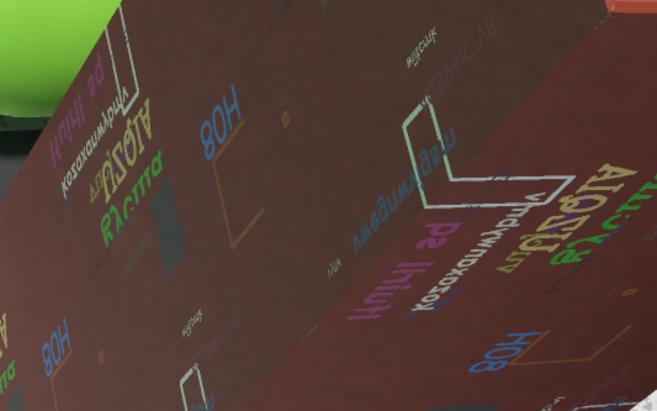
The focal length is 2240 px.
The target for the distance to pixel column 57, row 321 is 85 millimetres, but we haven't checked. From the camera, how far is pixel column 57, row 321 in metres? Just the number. 0.365
